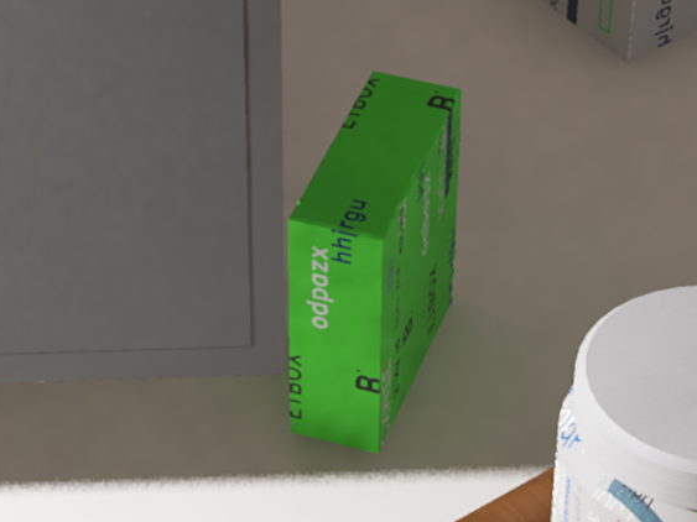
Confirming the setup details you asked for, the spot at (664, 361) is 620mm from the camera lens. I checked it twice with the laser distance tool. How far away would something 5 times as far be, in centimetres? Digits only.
310

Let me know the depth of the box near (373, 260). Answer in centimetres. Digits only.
75.9

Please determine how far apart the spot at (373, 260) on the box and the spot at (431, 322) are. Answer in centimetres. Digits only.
8.2

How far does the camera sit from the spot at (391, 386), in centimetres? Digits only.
80.4

